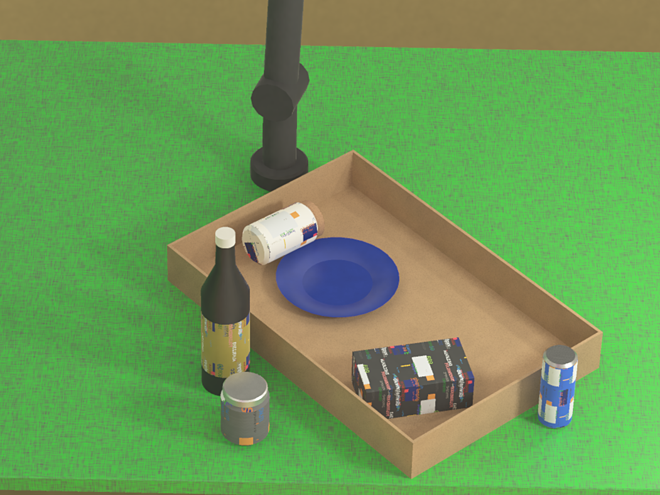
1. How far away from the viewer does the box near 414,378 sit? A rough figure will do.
4.6 meters
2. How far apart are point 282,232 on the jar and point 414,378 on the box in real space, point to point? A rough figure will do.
0.4 meters
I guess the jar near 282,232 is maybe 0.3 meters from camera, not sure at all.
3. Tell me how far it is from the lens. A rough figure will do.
4.8 meters
